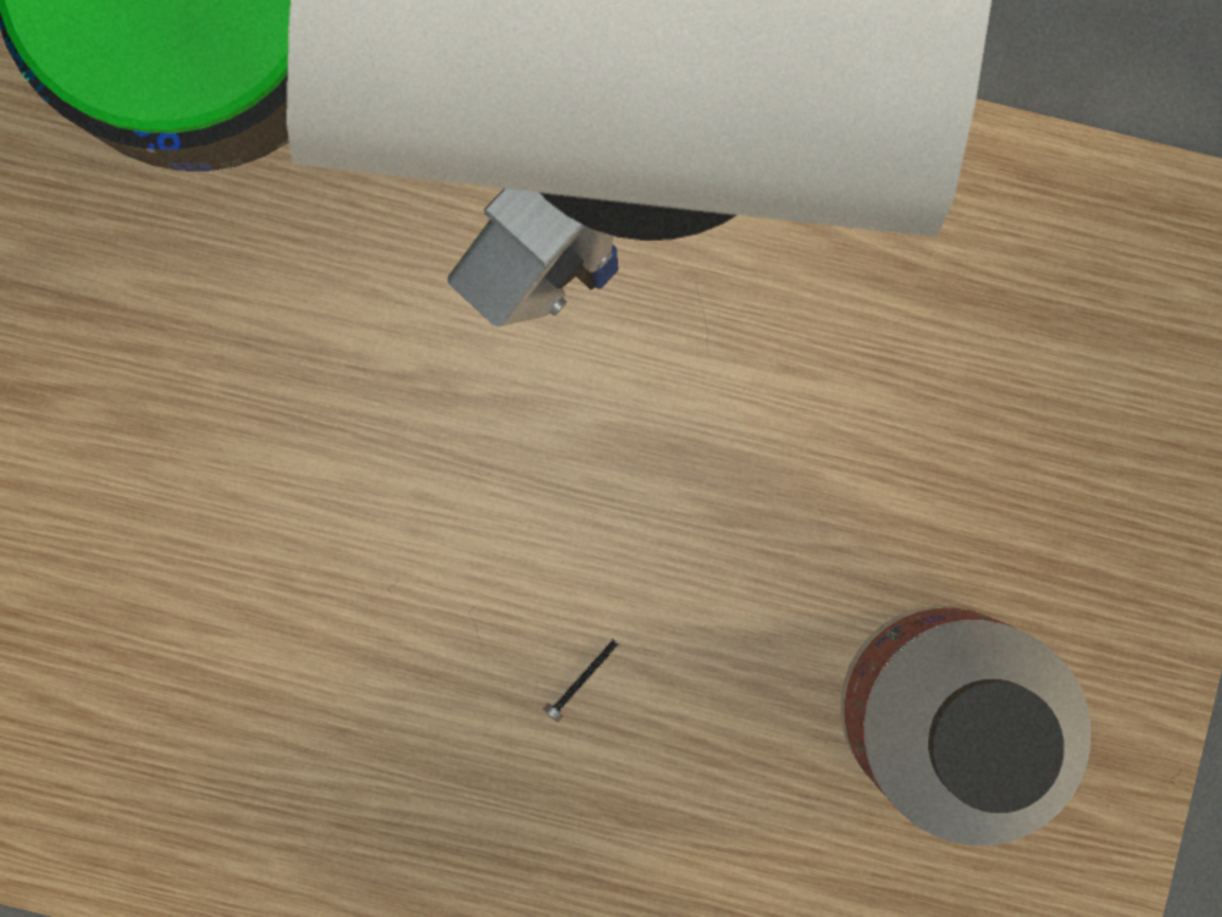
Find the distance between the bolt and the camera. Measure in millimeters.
1010
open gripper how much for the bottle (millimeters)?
52
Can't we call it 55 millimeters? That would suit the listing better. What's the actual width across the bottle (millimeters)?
52
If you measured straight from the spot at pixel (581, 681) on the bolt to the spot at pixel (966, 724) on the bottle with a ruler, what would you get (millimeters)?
154
